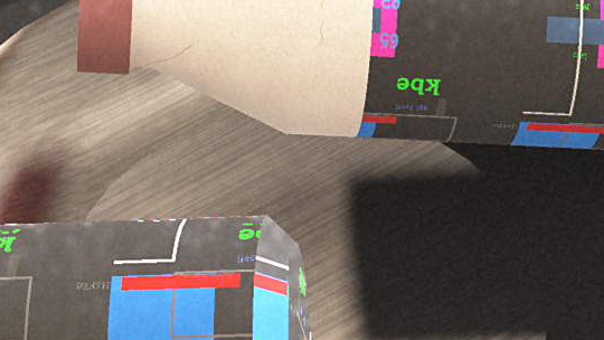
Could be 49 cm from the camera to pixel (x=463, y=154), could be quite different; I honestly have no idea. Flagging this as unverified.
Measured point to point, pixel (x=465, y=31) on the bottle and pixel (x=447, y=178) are 7 cm apart.
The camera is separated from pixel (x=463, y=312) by 60.4 cm.
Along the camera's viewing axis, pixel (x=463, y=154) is 63.6 cm out.
